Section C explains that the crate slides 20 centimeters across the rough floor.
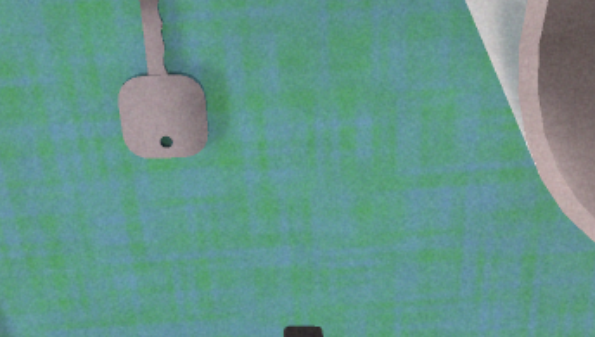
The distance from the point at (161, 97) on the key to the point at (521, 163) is 11.6 centimeters.
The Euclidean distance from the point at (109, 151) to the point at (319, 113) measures 6.7 centimeters.
